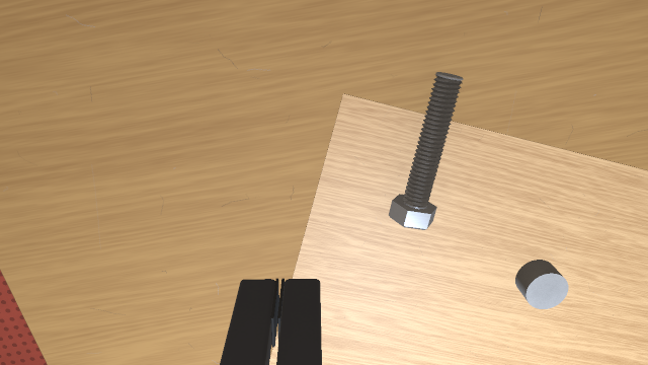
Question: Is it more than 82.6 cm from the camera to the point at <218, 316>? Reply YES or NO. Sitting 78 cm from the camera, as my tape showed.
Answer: NO.

